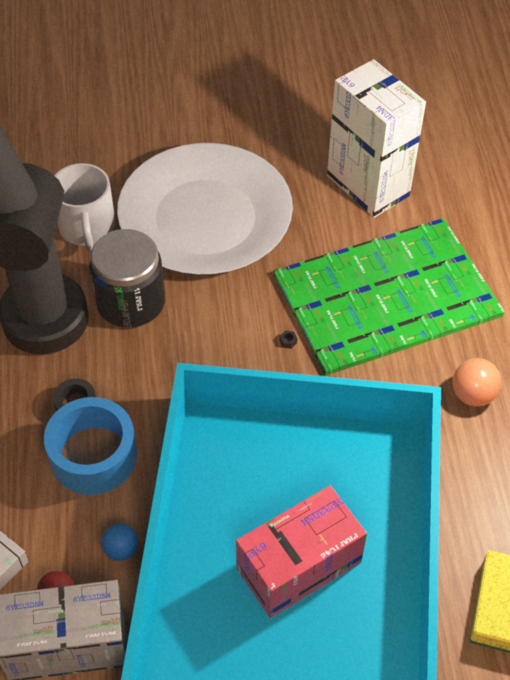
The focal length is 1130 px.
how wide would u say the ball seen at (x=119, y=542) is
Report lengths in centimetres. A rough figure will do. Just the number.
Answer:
4
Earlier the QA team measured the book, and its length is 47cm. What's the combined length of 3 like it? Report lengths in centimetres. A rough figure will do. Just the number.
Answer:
141
